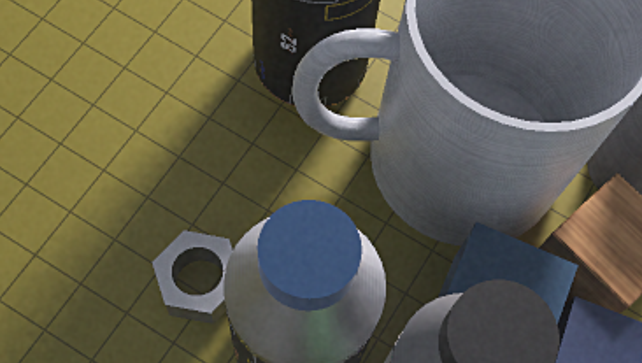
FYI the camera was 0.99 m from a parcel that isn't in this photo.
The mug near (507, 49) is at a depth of 0.37 m.
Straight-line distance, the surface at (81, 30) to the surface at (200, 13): 0.06 m.
